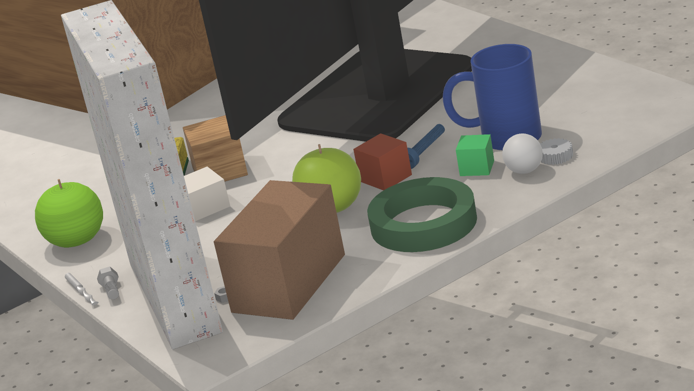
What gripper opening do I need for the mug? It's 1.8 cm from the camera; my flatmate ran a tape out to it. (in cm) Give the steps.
1.8 cm can't be right, so I'll go by the picture.
Distance ≈ 177.1 cm
Endpoints: (443, 104), (536, 92)
Span in the image = √((536 − 443)² + (104 − 92)²) = 94 px
Focal length ≈ 1610 px
Physical span = distance × span in the image / focal length = 177.1 × 94 / 1610 = 10.3 cm
